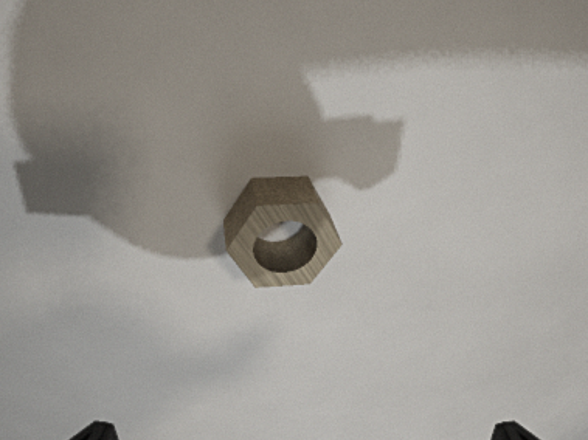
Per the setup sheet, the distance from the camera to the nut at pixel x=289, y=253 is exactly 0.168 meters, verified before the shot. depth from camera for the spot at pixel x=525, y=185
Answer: 0.18 meters.
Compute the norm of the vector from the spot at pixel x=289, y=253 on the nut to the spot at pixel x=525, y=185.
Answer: 0.096 meters
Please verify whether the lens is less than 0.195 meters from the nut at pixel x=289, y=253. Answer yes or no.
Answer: yes
